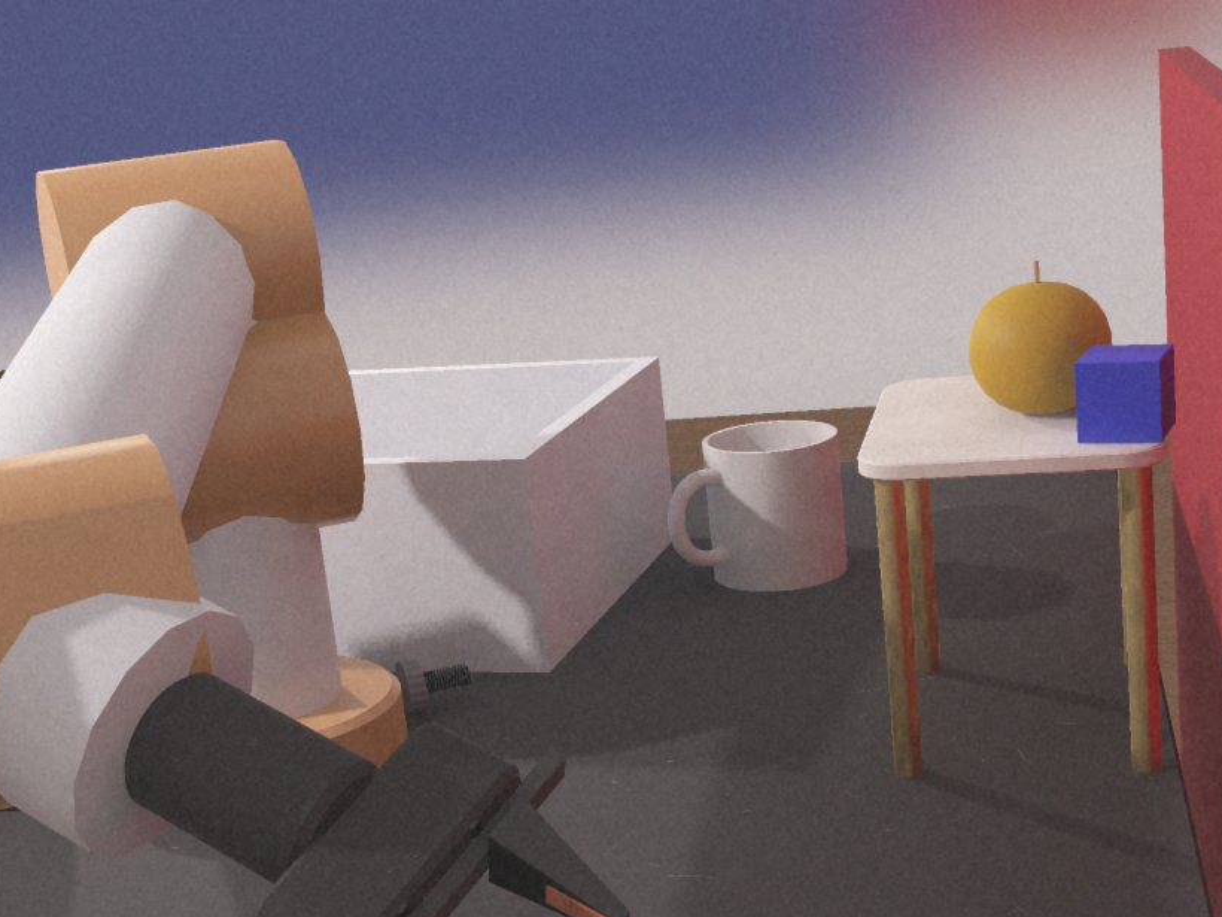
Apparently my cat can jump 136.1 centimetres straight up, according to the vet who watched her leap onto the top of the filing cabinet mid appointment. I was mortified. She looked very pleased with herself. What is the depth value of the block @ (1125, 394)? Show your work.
True size ≈ 4.2 cm
Edge pixels: (1076, 393), (1175, 393)
Apparent size = 1175 - 1076 = 99 px
Focal length ≈ 2110 px
Depth = focal length · true size / apparent size = 2110 · 4.2 / 99 = 89.5 cm
